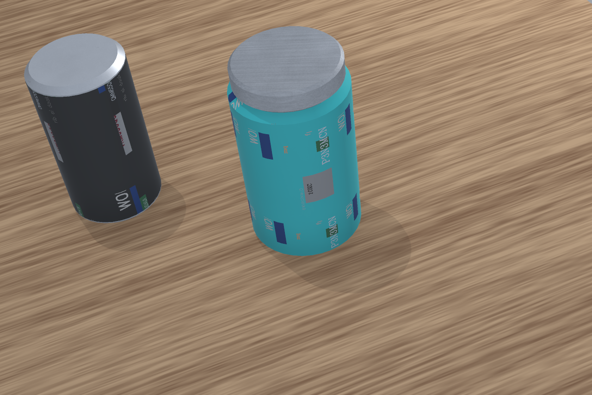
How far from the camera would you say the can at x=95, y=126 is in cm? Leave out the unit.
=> 58.1
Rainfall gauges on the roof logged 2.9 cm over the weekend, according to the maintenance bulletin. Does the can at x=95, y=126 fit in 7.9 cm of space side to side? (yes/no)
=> Yes
